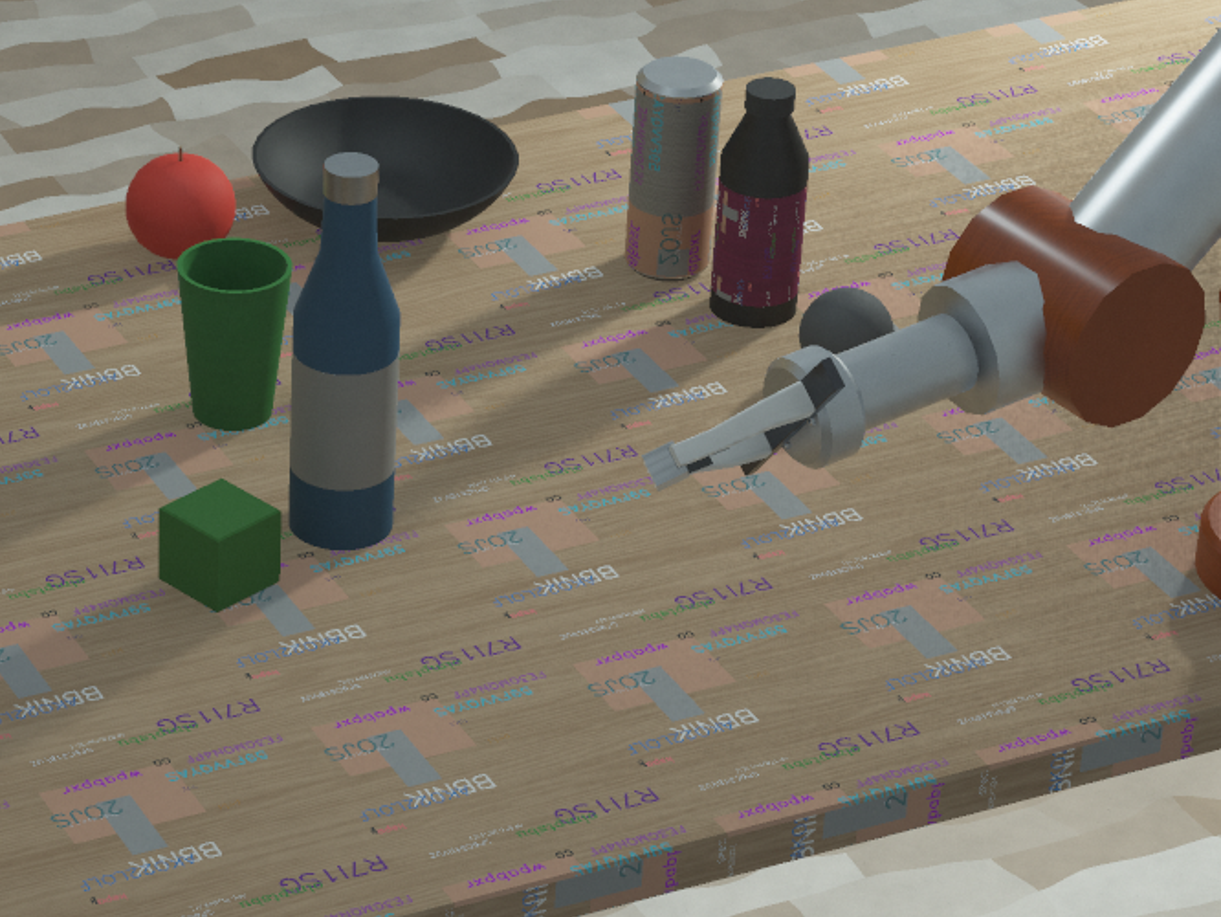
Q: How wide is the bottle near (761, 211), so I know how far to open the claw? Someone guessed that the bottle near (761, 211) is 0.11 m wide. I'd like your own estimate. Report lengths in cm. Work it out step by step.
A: Depth ≈ 286.8 cm
Endpoints: (717, 198), (805, 206)
Size in the image = sqrt((805 - 717)^2 + (206 - 198)^2) = 88 px
Focal length ≈ 4720 px
Physical size = depth * size in the image / focal length = 286.8 * 88 / 4720 = 5.3 cm
